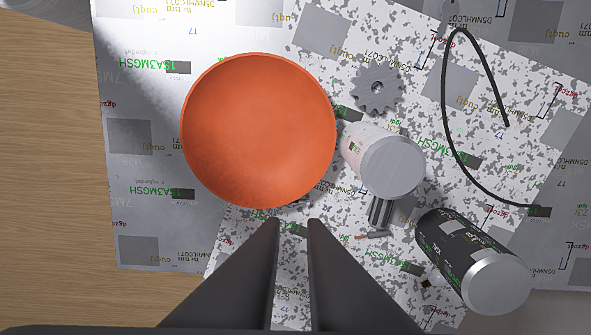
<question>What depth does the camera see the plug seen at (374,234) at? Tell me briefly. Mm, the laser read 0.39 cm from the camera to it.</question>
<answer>About 0.387 metres, going by the photo. Is 0.39 cm a typo?</answer>
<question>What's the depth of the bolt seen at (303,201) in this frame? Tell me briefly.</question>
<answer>The bolt seen at (303,201) sits about 0.373 metres away.</answer>
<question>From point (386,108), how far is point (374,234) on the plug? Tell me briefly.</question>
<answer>Just about 0.16 metres.</answer>
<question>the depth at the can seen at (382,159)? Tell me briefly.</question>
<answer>Around 0.234 metres.</answer>
